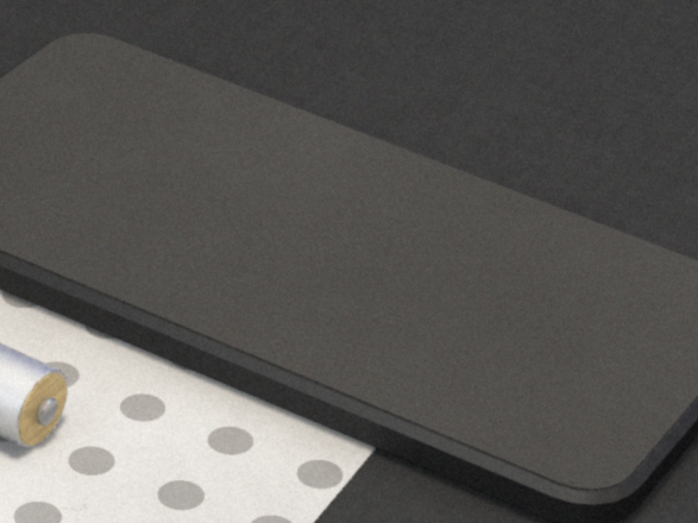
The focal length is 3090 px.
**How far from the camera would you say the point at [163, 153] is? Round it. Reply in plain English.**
Seen from the camera, the point at [163, 153] lies at a depth of 58 cm.

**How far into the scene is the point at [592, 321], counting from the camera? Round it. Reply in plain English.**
The point at [592, 321] has a depth from the camera of 55 cm.

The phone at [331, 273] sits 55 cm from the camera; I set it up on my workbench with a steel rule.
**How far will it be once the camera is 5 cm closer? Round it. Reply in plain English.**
Going by the figure you gave, it's 50 cm.

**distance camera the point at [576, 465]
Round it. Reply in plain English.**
The z-distance from the camera to the point at [576, 465] is 51 cm.

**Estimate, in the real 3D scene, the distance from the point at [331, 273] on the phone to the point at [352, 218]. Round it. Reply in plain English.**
The distance from the point at [331, 273] on the phone to the point at [352, 218] is 2 cm.

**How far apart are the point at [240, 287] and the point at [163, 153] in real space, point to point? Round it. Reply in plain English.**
The 3D distance between the point at [240, 287] and the point at [163, 153] comes to 4 cm.

